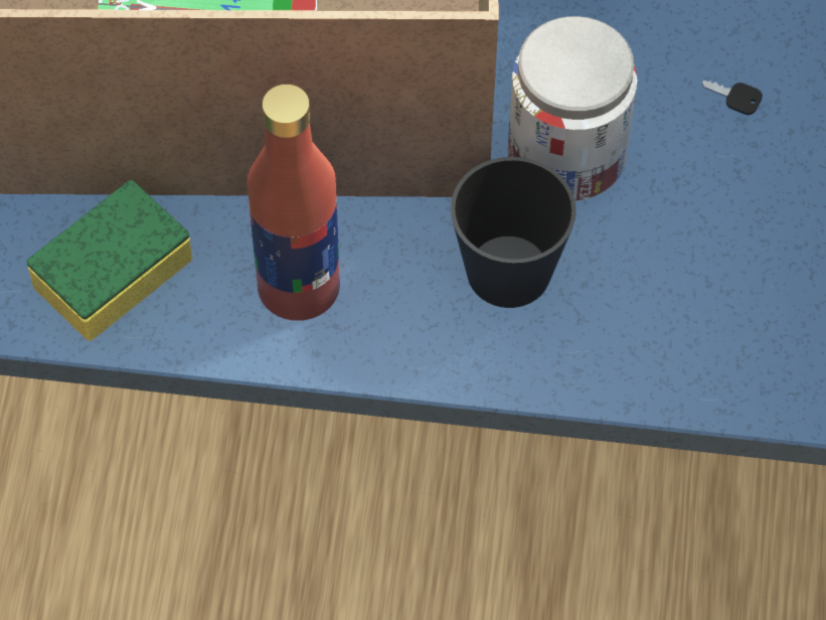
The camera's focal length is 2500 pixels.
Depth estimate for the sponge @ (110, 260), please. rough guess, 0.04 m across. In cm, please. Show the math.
Real size ≈ 7.4 cm
Edge pixels: (78, 219), (142, 299)
Size in the image = sqrt((142 - 78)^2 + (299 - 219)^2) = 102 px
Distance = focal length * real size / size in the image = 2500 * 7.4 / 102 = 181.4 cm
